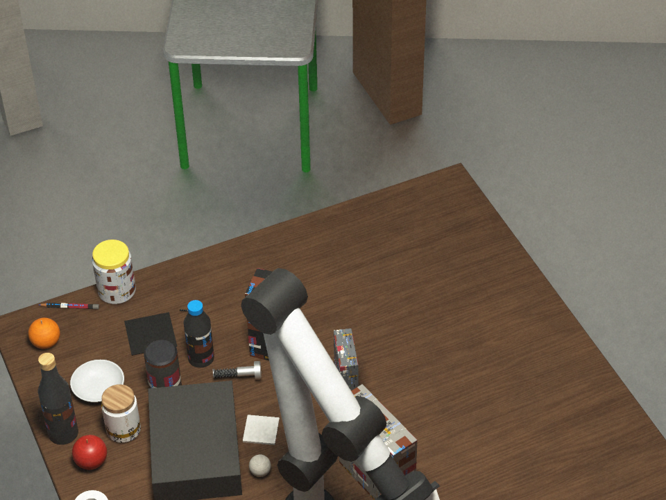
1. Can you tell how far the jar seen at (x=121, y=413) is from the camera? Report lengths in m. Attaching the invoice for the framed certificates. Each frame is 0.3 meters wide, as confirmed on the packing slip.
3.06
